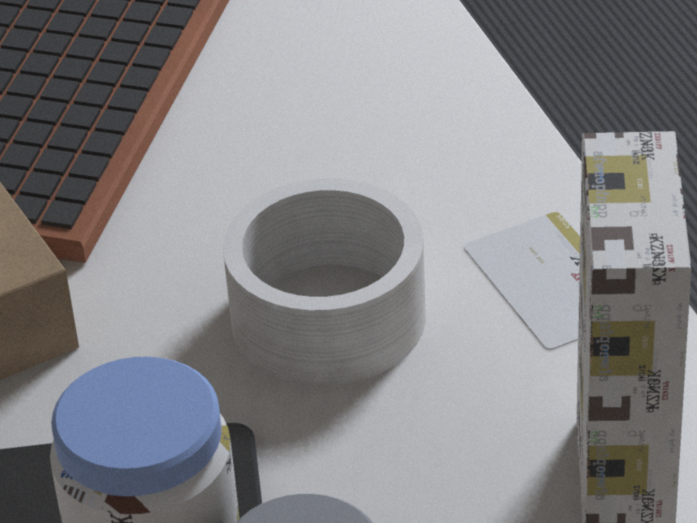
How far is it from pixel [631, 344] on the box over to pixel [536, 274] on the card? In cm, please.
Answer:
22.7 cm
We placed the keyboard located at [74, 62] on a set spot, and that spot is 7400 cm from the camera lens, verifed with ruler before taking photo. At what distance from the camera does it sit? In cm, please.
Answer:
7400 cm can't be right. It looks like about 127.9 cm.
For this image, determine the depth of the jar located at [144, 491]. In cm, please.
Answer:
89.1 cm
